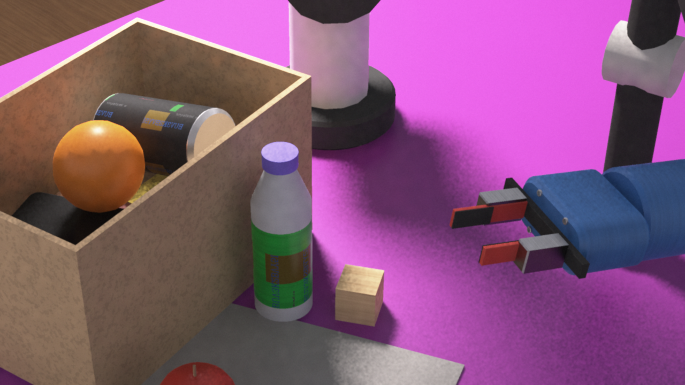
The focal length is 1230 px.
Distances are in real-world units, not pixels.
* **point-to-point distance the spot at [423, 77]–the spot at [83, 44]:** 41.2 centimetres
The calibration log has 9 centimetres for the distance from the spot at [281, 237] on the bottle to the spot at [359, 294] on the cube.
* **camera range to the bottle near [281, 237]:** 101.9 centimetres
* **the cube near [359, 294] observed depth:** 105.5 centimetres
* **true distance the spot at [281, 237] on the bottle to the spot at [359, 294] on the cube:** 9 centimetres
